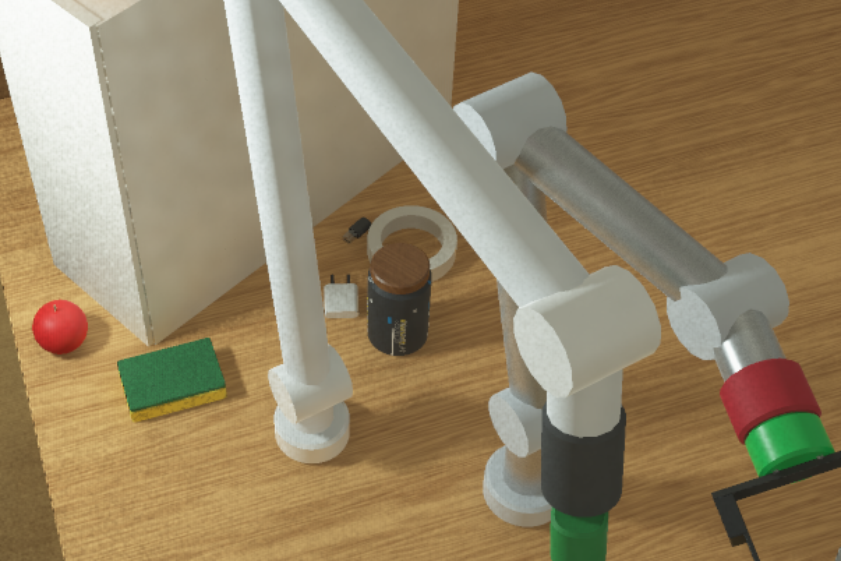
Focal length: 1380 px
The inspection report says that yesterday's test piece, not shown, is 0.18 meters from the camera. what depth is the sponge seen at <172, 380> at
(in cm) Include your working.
Real span ≈ 7.3 cm
Endpoints: (164, 349), (180, 409)
Apparent span = √((180 - 164)² + (409 - 349)²) = 62 px
Depth = focal length · real span / apparent span = 1380 · 7.3 / 62 = 162.5 cm
